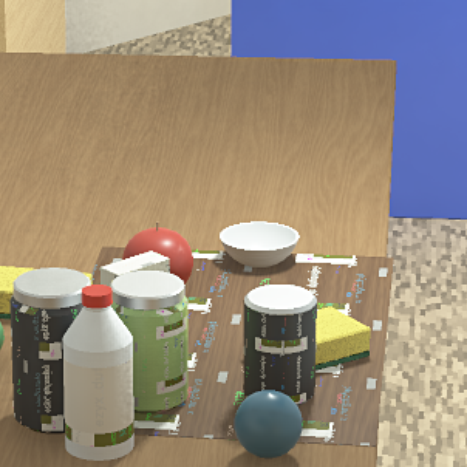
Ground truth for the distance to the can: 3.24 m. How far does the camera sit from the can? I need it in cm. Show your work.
Depth ≈ 324.0 cm (given)
No estimate is needed, so the answer is 324.0 cm.
